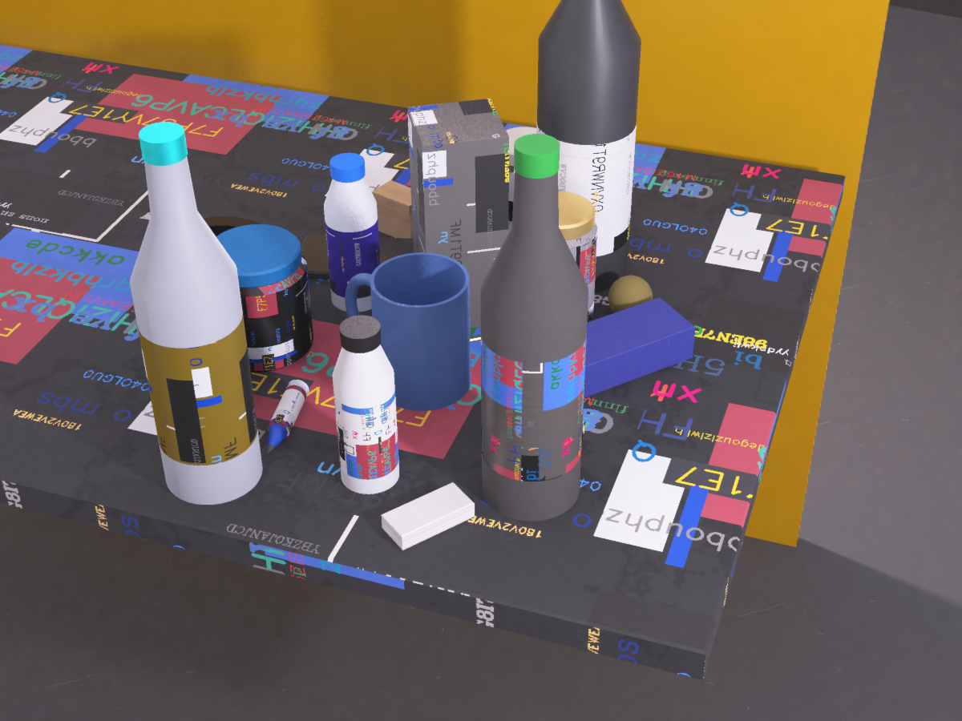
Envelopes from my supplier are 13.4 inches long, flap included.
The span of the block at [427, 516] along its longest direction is 2.7 inches.
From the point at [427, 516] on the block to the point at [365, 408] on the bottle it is 3.7 inches.
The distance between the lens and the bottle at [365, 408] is 42.4 inches.
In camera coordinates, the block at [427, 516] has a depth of 42.7 inches.
